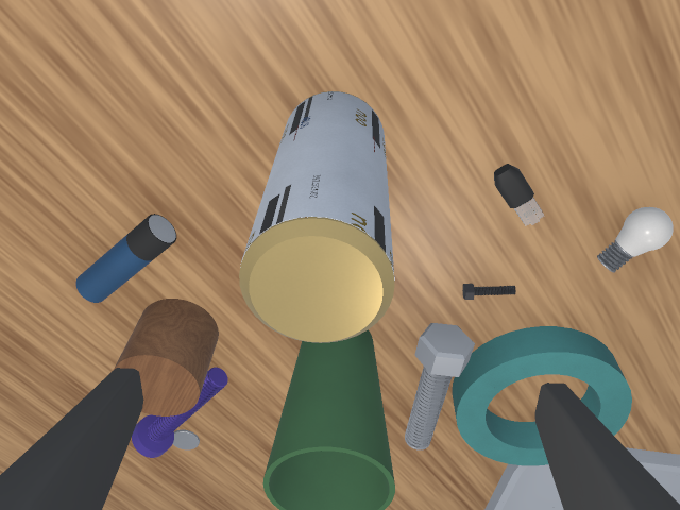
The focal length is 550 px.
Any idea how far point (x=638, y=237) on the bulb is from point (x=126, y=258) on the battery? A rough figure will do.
0.29 meters
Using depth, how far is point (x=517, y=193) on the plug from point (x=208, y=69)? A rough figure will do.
0.17 meters
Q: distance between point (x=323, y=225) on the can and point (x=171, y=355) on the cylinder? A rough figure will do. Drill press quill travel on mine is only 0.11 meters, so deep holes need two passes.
0.19 meters
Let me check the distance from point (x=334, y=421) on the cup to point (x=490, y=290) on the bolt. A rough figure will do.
0.13 meters
